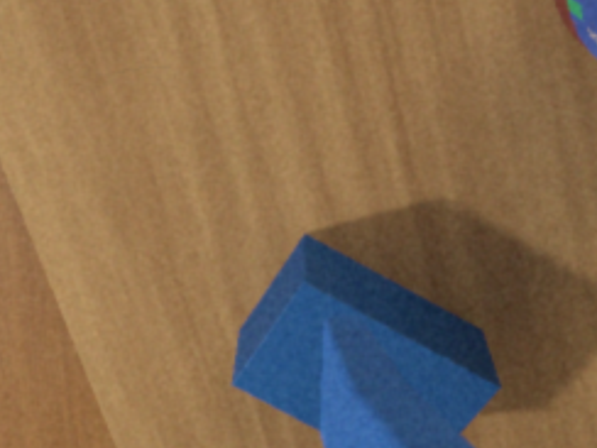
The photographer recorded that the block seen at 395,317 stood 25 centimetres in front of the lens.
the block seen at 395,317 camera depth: 25 centimetres
